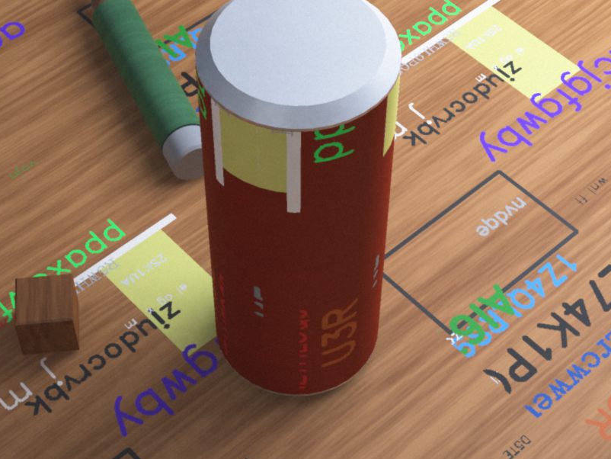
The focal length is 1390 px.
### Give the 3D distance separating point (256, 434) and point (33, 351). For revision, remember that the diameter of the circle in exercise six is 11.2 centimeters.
7.8 centimeters

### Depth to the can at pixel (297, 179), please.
35.5 centimeters

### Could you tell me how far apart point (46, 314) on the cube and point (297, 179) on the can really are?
12.4 centimeters

